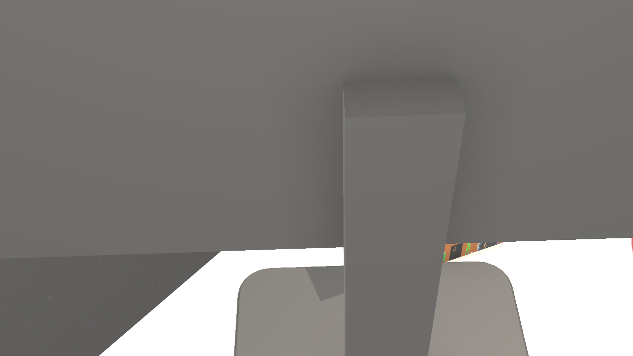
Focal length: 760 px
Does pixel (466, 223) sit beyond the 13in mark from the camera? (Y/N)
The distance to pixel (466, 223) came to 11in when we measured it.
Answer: N
